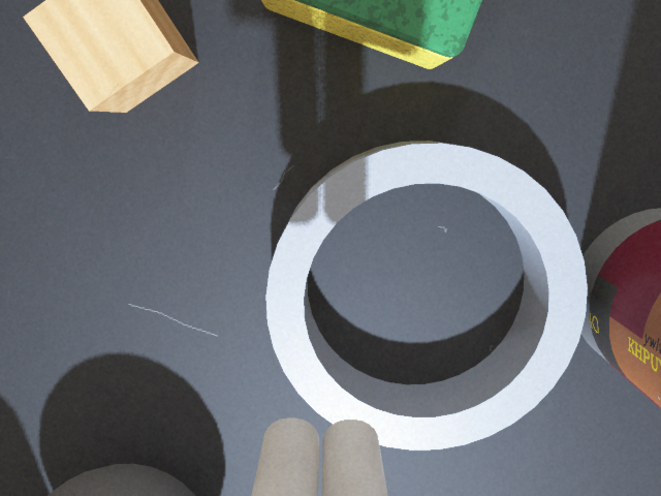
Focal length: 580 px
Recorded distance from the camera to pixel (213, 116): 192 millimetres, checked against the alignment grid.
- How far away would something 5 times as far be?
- That comes to 960 millimetres.
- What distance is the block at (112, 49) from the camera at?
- The depth is 159 millimetres.
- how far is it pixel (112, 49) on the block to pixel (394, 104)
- I get 88 millimetres.
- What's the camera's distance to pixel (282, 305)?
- That's 180 millimetres.
